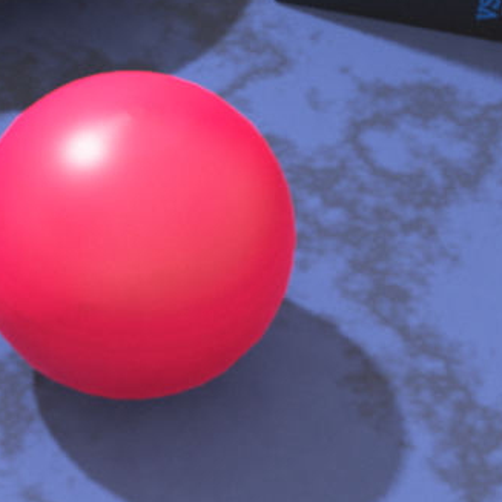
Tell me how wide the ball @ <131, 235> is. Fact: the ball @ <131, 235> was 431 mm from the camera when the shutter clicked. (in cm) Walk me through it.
Depth ≈ 43.1 cm (from the question)
Edges: (16, 350), (246, 120)
Apparent size = √((246 − 16)² + (350 − 120)²) = 325 px
Focal length ≈ 2160 px
Real size = depth × apparent size / focal length = 43.1 × 325 / 2160 = 6.5 cm
